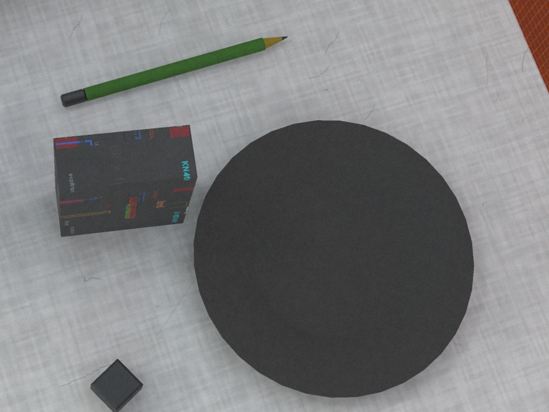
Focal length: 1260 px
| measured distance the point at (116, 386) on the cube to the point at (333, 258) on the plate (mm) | 153 |
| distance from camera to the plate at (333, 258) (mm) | 759 |
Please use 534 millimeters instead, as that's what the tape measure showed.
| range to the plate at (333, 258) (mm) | 534 |
